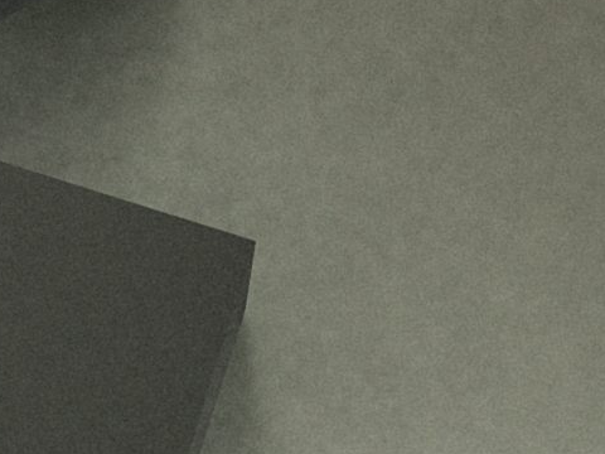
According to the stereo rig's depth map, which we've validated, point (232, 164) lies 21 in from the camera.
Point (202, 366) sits 19.3 in from the camera.
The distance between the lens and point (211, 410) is 20.5 in.
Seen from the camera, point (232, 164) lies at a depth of 21 in.
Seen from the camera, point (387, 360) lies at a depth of 20.9 in.
